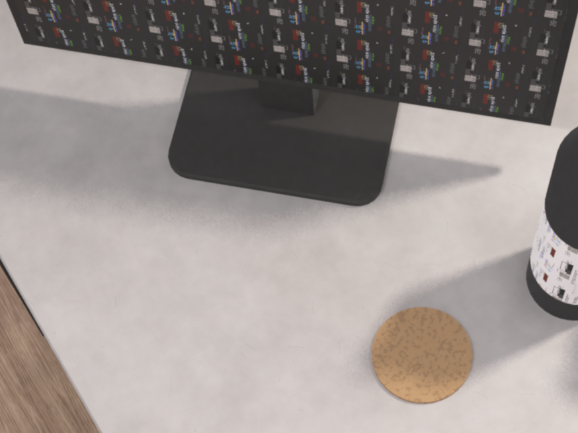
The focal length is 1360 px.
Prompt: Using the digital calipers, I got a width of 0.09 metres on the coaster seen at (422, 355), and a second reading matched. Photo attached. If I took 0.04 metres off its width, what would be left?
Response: 0.05 metres

